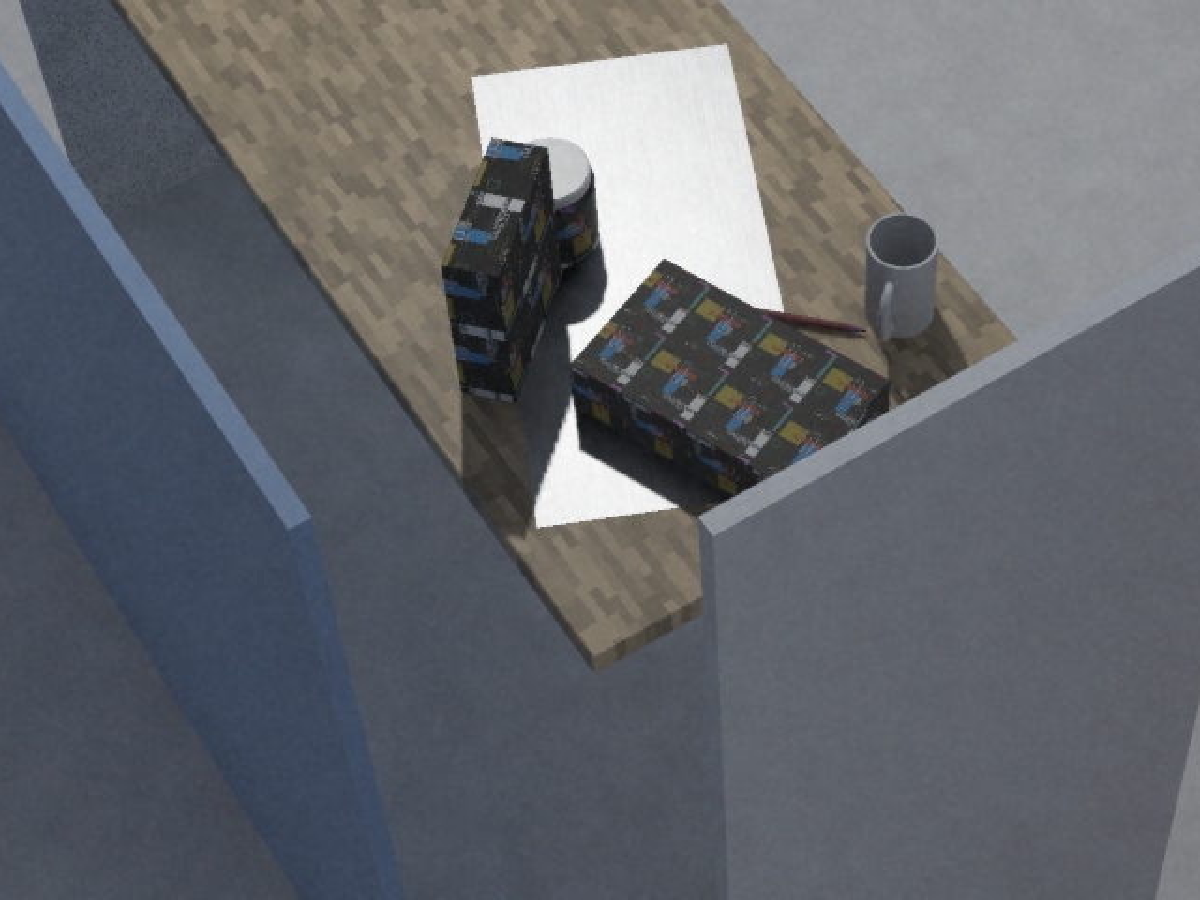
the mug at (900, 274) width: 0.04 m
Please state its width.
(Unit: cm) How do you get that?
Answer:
True span ≈ 4.0 cm (your figure)
Answer: 4.0 cm
